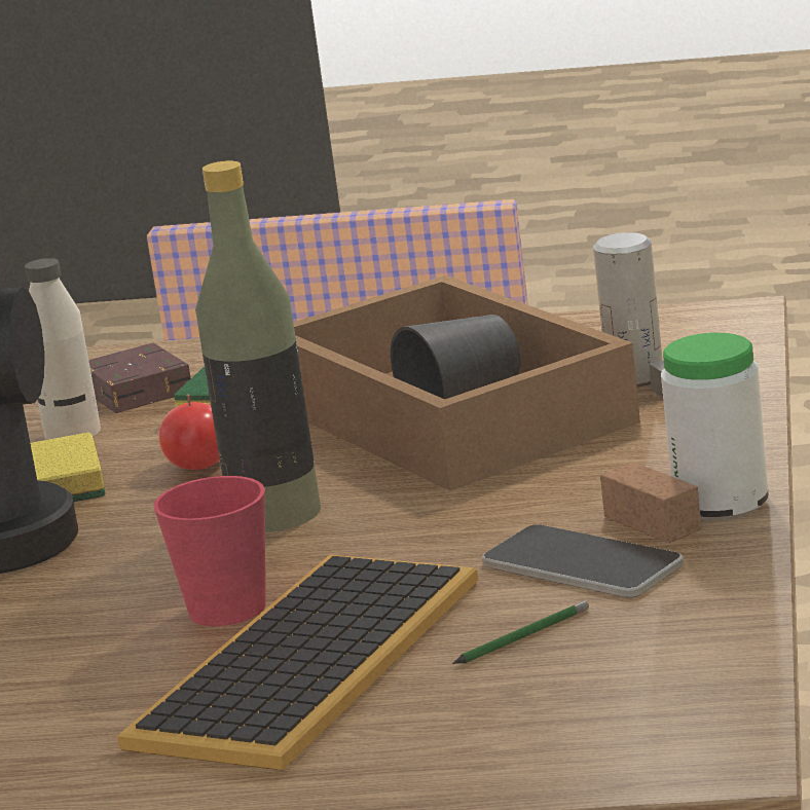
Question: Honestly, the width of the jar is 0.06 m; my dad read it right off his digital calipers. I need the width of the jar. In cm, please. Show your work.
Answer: Actual size ≈ 6.0 cm (given)
Answer: 6.0 cm
